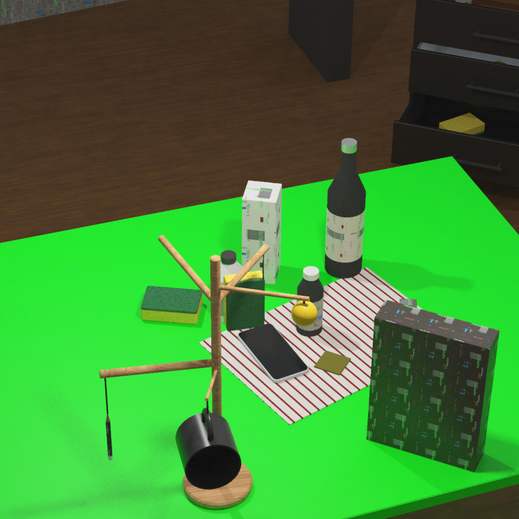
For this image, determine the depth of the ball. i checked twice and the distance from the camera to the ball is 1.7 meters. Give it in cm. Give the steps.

Depth = 170.0 cm (from the question)
Answer: 170.0 cm
